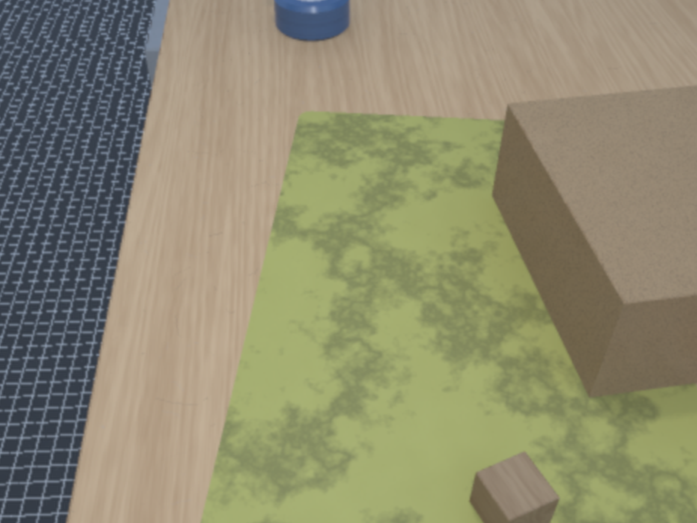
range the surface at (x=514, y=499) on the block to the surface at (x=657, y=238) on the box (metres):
0.168
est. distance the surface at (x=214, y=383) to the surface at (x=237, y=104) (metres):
0.308
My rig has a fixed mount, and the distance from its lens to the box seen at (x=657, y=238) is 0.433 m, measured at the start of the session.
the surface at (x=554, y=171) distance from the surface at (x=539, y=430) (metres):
0.157
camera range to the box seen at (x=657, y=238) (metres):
0.433
